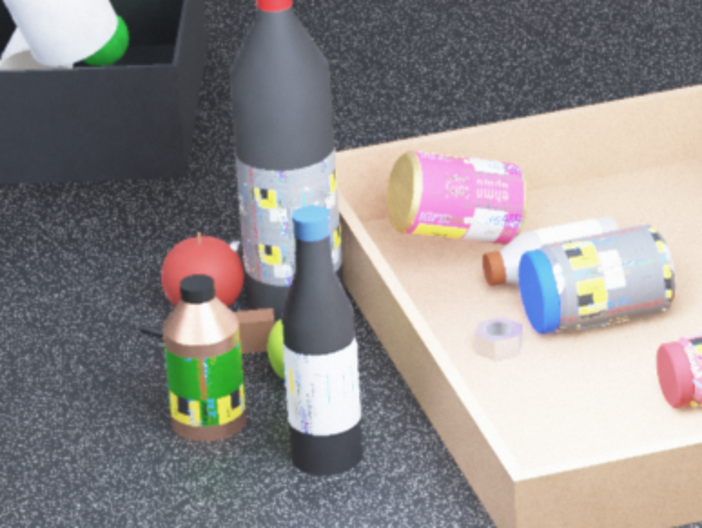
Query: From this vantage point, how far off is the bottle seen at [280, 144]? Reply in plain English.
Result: The bottle seen at [280, 144] is at a depth of 3.18 meters.
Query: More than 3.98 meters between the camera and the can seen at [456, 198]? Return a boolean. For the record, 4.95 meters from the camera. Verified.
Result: True
